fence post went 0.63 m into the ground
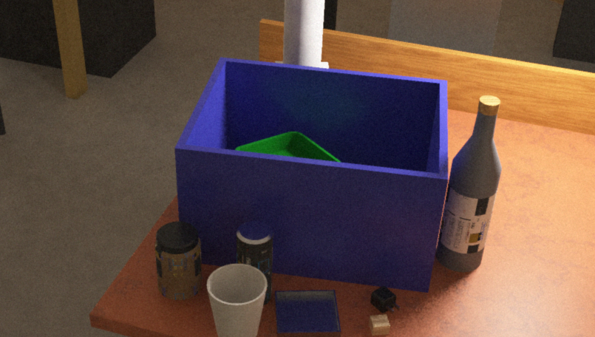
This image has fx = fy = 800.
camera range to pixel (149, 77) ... 3.401 m
